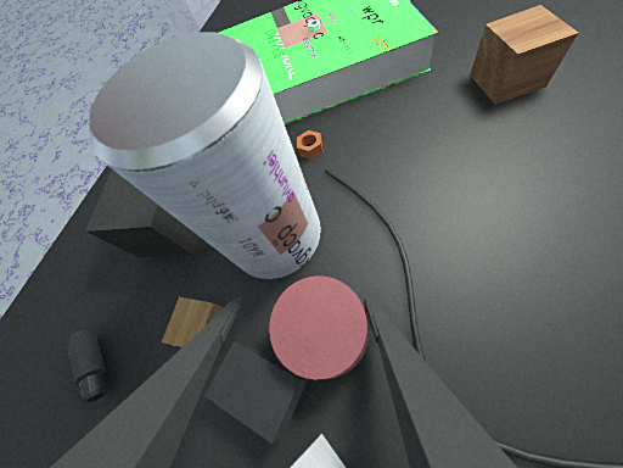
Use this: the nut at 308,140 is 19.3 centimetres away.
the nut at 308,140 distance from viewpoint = 19.3 centimetres
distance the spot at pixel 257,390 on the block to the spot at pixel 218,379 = 1.9 centimetres
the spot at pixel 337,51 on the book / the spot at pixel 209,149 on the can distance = 16.6 centimetres
